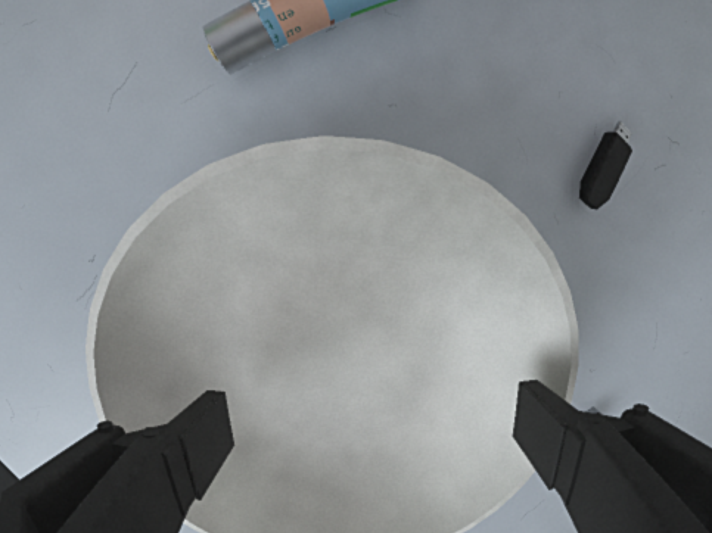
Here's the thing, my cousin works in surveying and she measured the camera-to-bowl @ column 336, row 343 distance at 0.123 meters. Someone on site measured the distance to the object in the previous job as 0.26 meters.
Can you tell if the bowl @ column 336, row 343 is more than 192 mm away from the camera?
no
